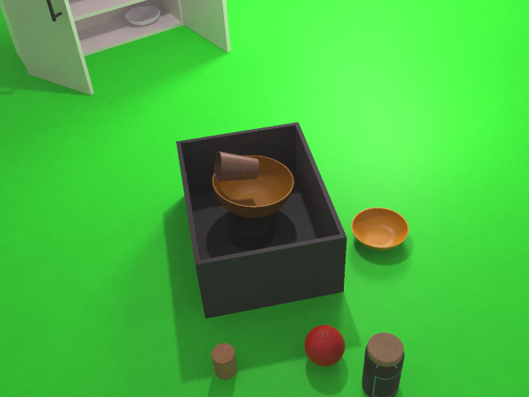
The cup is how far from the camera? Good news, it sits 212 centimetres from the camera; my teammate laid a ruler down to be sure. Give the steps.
Depth ≈ 212.0 cm (from the question)
So the depth is 212.0 cm.
